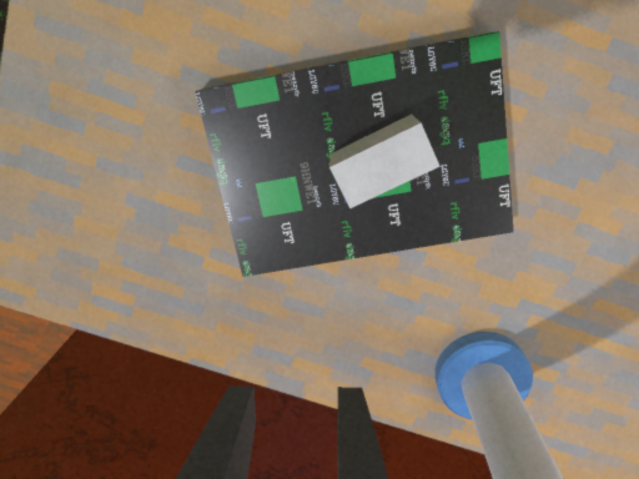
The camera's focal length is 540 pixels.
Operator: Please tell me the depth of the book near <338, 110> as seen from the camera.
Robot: ~43 centimetres.
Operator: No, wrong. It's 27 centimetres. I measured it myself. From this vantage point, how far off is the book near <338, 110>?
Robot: 27 centimetres.
